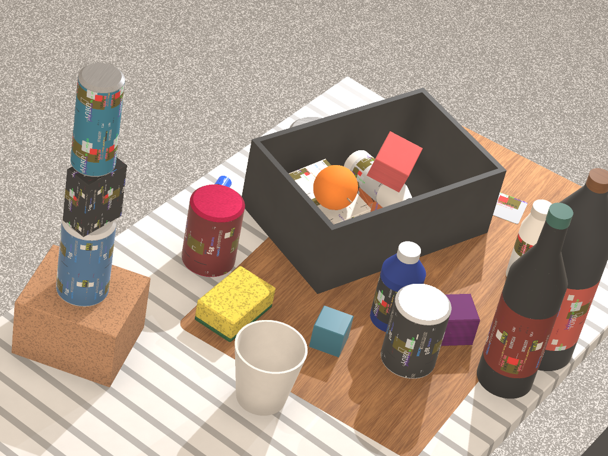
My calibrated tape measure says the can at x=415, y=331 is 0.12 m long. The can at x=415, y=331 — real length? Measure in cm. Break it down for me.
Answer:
Real size = 12.0 cm (your figure)
No estimate is needed, so the answer is 12.0 cm.
